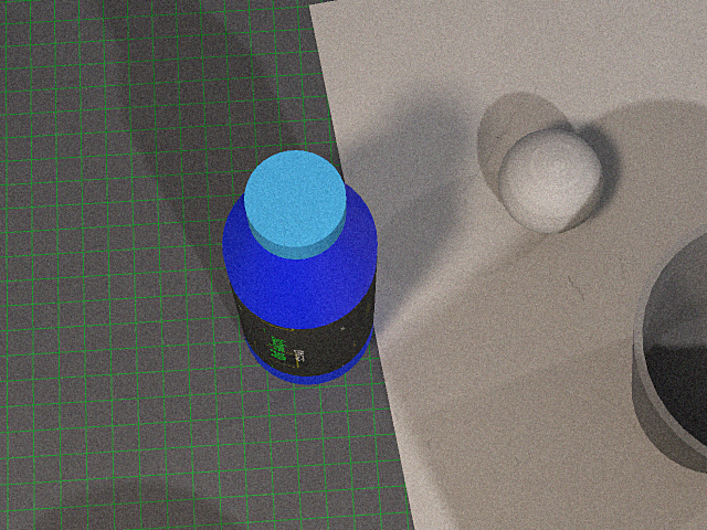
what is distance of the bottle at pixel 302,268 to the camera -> The distance from the camera to the bottle at pixel 302,268 is 19.3 in.
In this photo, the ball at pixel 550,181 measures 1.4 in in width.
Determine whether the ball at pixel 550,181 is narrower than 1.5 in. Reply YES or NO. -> YES
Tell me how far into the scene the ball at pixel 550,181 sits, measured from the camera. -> The camera is separated from the ball at pixel 550,181 by 21.2 in.
